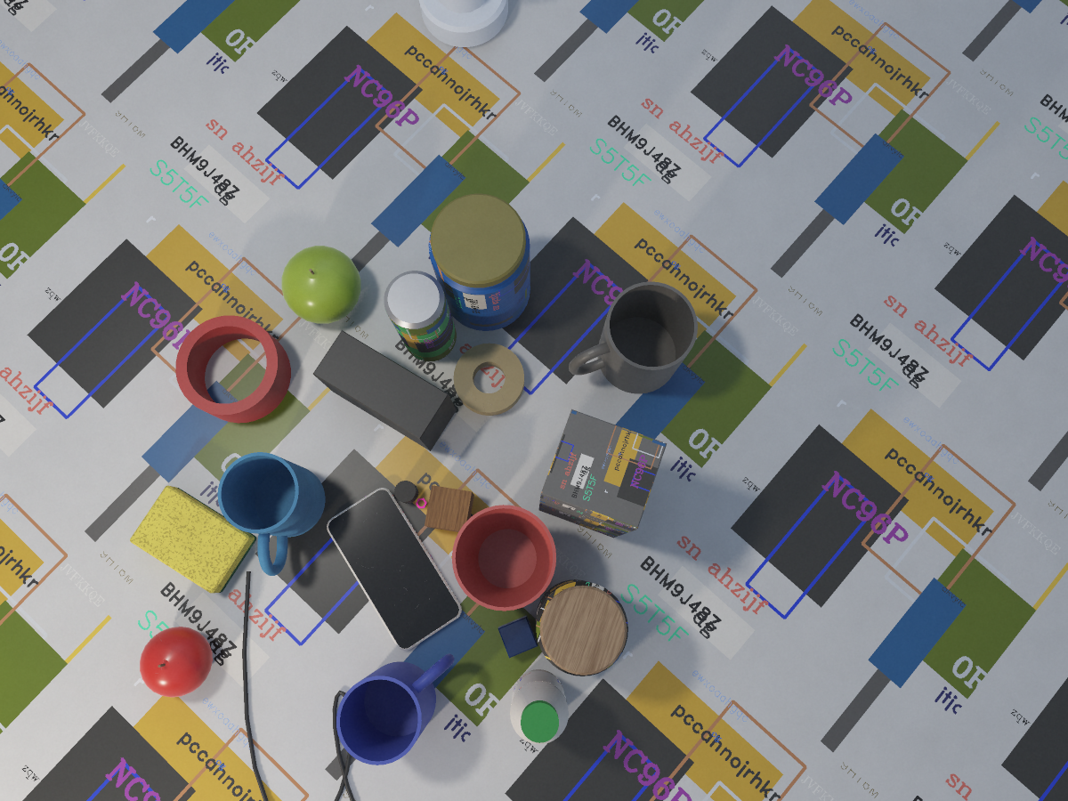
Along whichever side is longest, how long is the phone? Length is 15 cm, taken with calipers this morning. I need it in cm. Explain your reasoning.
Physical span ≈ 15.0 cm (given)
Answer: 15.0 cm
